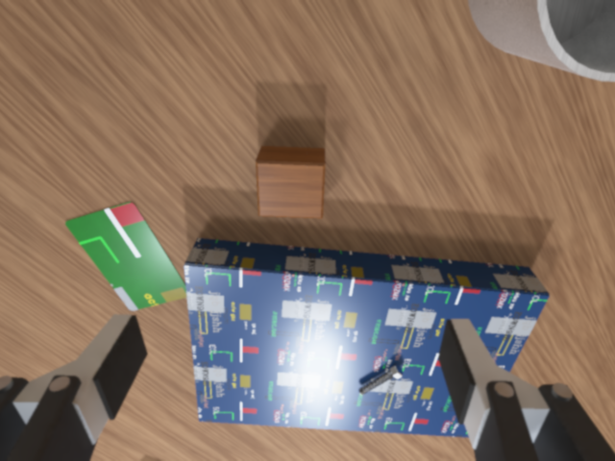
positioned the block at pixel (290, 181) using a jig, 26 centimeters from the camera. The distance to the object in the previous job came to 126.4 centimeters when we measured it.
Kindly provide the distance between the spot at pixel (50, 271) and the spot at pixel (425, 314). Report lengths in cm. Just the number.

31.8

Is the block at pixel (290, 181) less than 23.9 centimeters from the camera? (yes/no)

No.

